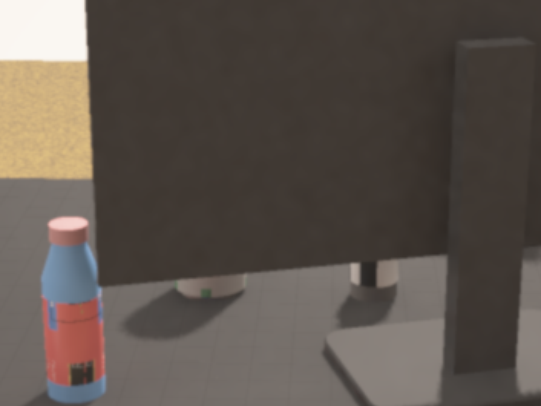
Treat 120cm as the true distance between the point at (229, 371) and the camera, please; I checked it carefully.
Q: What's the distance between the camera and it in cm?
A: 120cm from the camera.
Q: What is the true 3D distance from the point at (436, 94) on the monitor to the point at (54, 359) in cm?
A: Straight line: 35.8cm.
